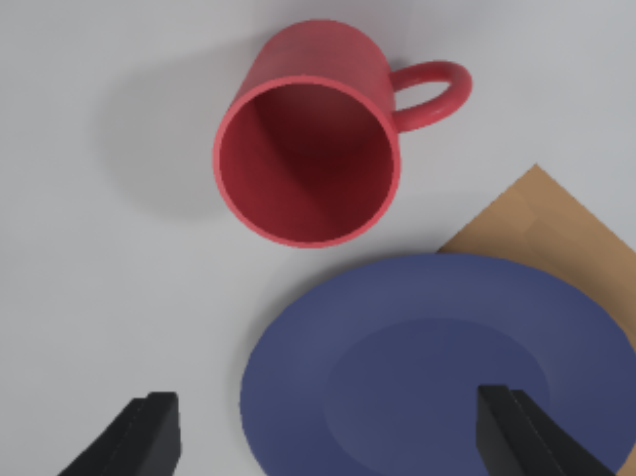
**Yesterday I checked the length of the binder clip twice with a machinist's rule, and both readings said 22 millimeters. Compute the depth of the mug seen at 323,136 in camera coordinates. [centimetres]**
37.1

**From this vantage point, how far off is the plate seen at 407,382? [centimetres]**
45.9

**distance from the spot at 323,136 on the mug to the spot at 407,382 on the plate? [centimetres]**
18.7

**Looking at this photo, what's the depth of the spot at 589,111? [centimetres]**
35.7

